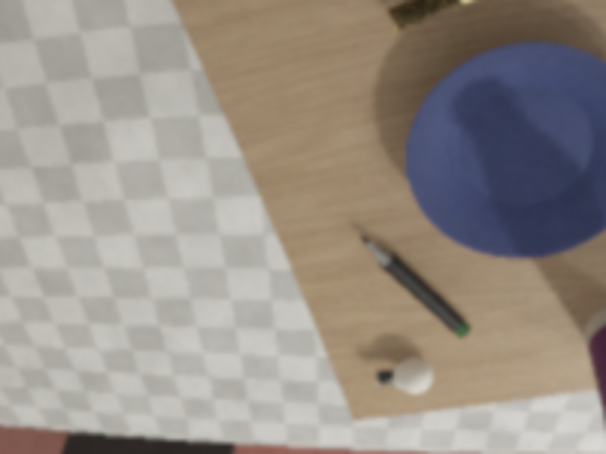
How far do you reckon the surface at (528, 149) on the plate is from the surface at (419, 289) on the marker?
I'd say 13 cm.
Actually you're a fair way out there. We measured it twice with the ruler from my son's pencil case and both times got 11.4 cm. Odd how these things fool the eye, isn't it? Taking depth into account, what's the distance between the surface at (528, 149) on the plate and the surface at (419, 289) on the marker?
It comes to 11.4 cm.
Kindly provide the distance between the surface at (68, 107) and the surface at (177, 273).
13.6 cm
